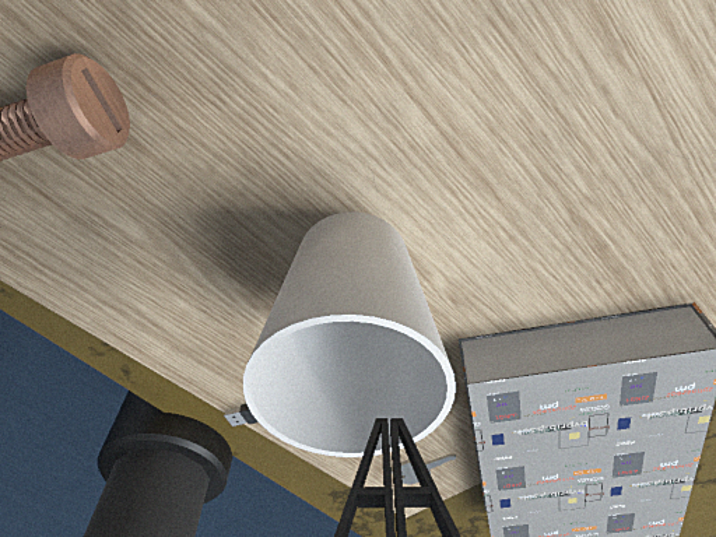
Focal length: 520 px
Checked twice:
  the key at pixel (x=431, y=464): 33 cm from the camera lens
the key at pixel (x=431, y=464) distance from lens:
33 cm
